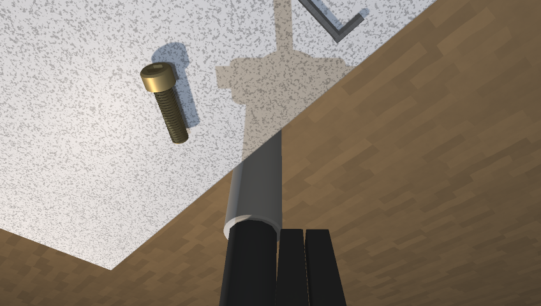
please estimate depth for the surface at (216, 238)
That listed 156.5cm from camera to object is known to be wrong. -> 186.5cm
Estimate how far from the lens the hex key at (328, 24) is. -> 29.3cm
